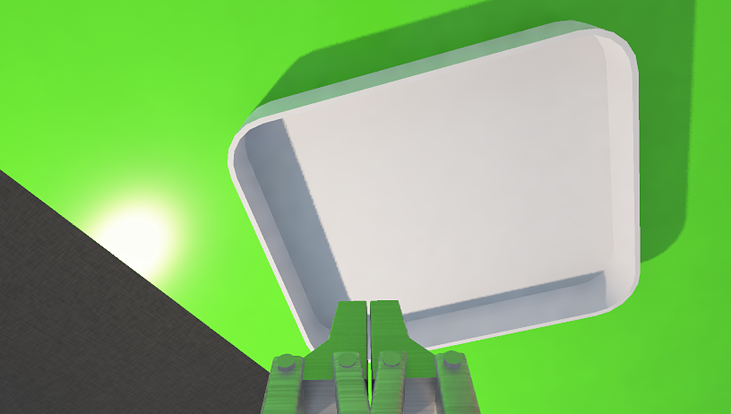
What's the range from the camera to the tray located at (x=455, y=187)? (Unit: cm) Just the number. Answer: 38
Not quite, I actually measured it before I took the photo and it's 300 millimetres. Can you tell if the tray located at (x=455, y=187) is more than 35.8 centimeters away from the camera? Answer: no
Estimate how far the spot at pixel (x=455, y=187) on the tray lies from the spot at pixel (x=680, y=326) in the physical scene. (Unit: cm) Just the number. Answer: 21.5
